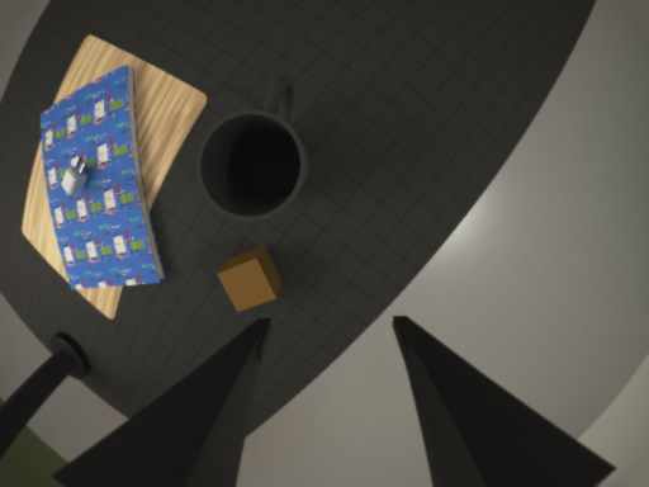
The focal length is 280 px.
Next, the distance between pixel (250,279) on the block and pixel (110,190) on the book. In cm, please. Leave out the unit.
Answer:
19
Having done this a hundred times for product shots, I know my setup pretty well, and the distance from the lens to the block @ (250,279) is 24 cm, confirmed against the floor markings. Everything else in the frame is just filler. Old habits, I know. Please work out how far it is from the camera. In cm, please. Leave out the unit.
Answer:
24
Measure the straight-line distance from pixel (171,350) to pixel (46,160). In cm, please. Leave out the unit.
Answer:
30.6
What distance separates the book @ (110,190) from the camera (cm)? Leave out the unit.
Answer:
23.7
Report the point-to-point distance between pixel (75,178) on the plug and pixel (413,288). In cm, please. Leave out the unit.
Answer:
109.5
